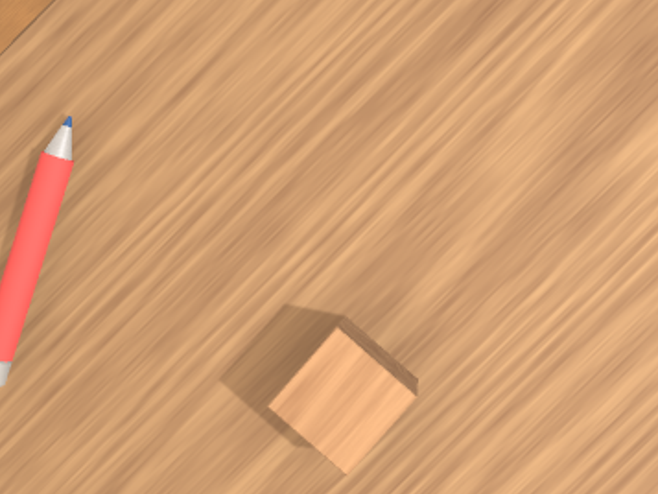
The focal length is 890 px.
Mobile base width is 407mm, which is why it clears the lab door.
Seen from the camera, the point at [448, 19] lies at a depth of 400mm.
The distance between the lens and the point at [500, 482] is 403mm.
